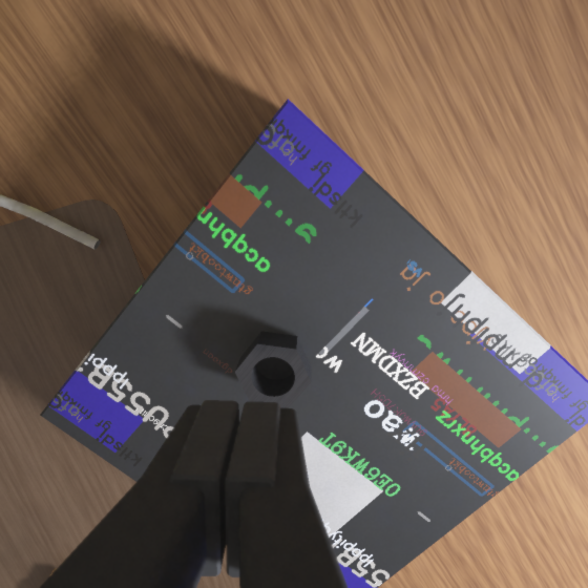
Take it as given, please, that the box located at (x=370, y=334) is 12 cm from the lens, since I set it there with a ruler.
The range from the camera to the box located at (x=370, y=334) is 12 cm.
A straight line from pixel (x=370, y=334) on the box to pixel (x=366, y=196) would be 3.9 cm long.
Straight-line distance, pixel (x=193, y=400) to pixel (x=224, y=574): 11.6 cm.
